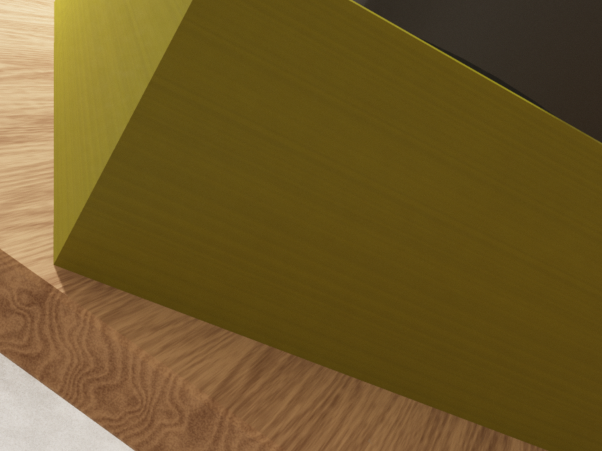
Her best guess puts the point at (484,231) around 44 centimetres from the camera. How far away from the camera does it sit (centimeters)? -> 34.6 centimetres.
